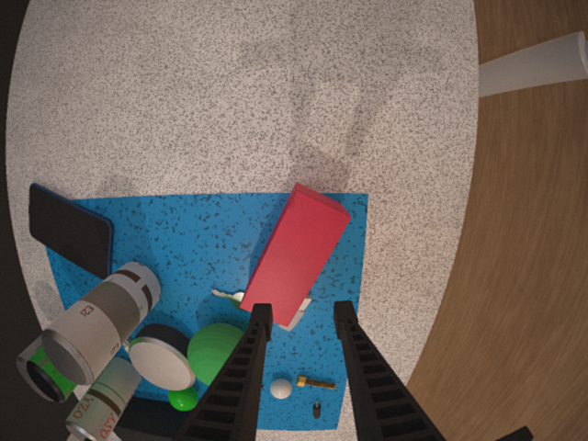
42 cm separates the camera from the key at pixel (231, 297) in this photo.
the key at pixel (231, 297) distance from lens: 42 cm
